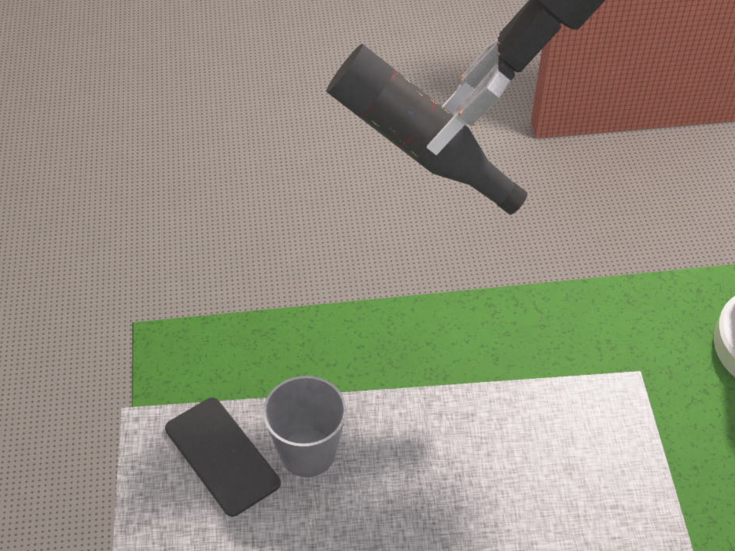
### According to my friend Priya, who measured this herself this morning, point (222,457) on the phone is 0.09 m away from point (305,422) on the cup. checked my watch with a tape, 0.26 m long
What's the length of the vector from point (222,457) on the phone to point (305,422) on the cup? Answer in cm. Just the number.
9

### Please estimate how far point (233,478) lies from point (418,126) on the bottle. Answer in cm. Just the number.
39.2

